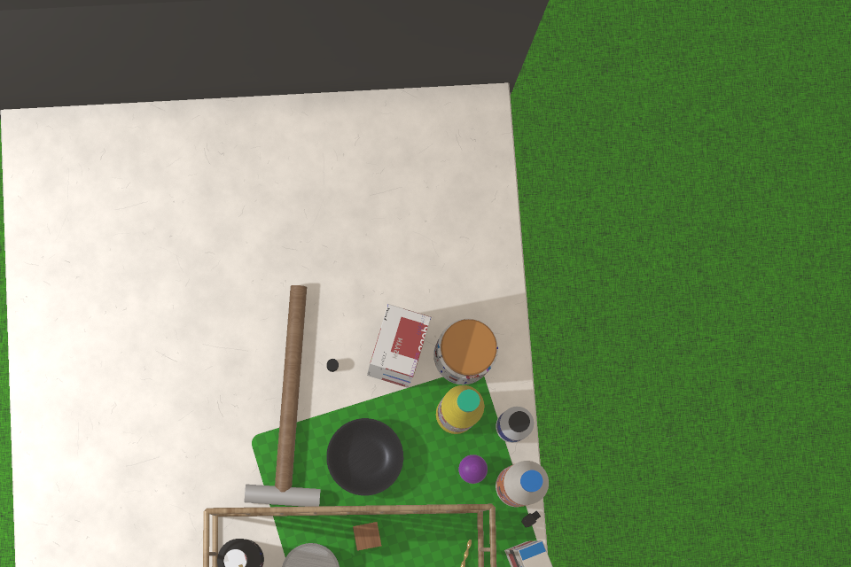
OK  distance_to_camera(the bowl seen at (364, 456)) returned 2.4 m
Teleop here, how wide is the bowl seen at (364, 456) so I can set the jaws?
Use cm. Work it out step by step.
Distance ~ 240.0 cm (from the question)
Endpoints: (326, 456), (402, 456)
Span in pixels = 402 - 326 = 76 px
Focal length ~ 1650 px
True span = distance * span in pixels / focal length = 240.0 * 76 / 1650 = 11.1 cm
